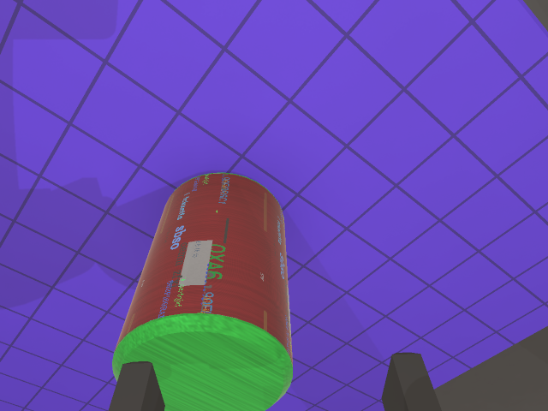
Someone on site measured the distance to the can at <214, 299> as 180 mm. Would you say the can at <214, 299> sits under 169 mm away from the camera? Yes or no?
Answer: No
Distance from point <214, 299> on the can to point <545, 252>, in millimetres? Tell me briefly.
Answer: Straight-line distance, point <214, 299> on the can to point <545, 252>: 273 mm.
